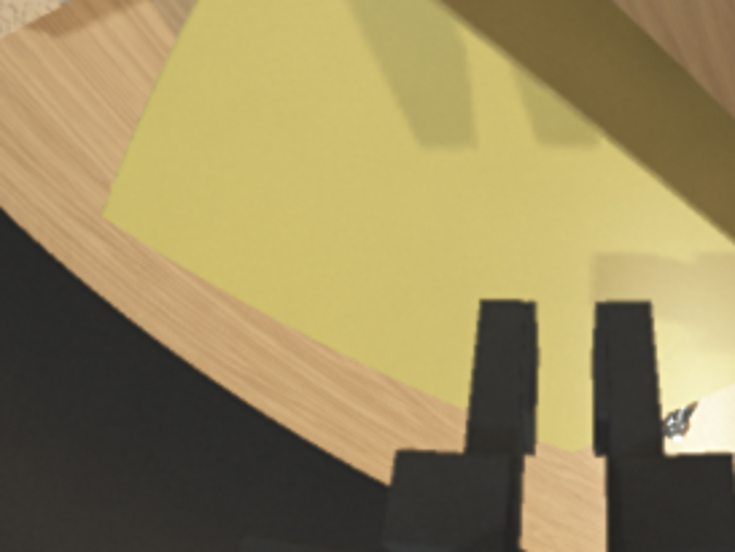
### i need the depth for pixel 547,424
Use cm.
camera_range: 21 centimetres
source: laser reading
21 centimetres.

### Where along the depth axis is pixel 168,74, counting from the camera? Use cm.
12.6 centimetres.

